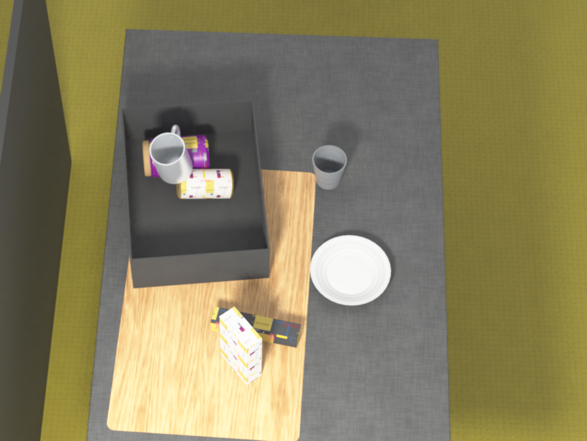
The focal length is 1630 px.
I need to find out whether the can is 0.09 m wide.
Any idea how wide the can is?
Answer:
0.06 m.
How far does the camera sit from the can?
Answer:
3.65 m.
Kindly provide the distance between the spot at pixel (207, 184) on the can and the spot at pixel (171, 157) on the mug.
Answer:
0.1 m.
